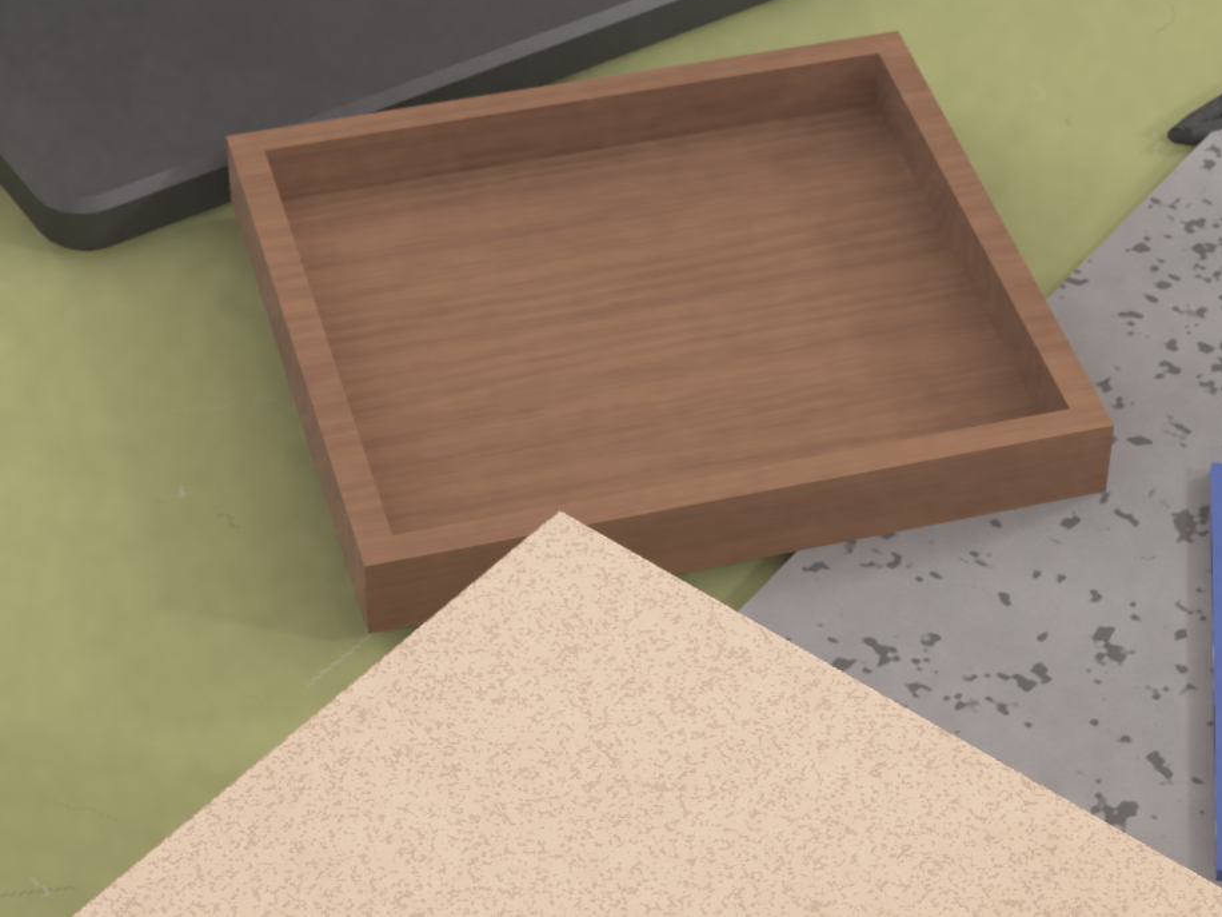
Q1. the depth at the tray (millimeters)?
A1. 646 millimetres

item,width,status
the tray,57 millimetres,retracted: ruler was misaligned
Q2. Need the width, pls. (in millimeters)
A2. 124 millimetres

